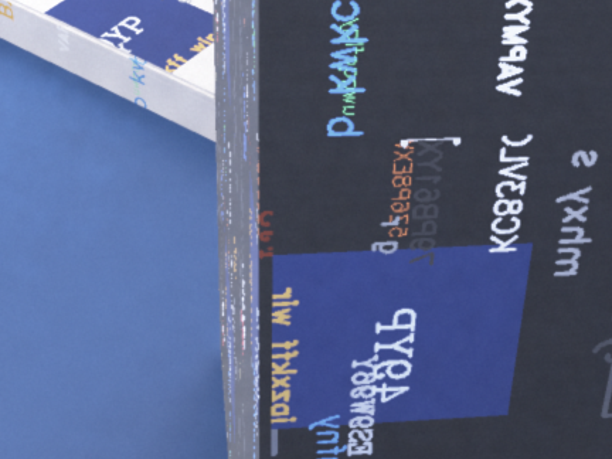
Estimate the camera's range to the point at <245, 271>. around 24.1 centimeters
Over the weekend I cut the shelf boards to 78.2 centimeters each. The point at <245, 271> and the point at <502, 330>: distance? around 4.5 centimeters
